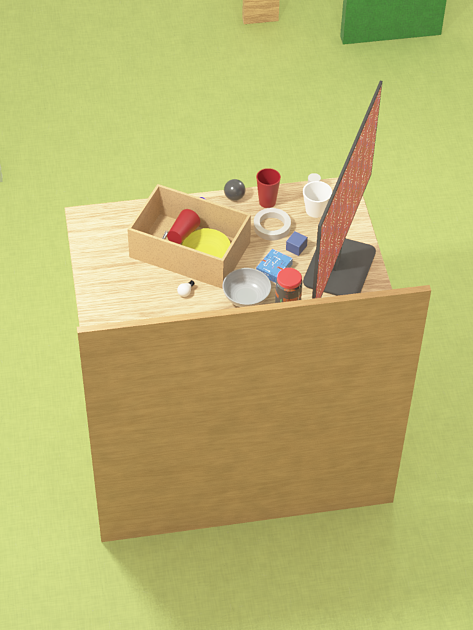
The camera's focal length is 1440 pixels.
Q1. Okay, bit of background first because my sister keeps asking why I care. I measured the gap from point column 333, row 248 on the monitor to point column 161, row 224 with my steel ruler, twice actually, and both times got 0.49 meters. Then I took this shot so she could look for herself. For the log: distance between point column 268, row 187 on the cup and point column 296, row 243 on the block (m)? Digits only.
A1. 0.16

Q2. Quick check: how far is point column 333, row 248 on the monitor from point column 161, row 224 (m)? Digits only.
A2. 0.49

